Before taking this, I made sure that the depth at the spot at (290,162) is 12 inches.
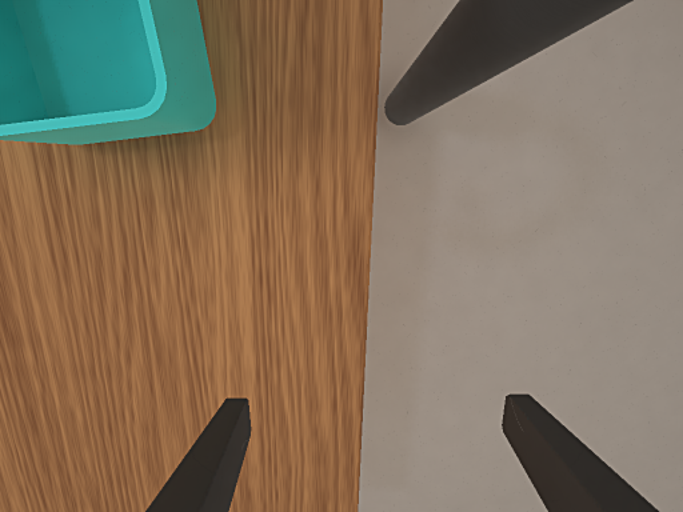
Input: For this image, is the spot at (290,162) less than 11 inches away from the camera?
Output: No.
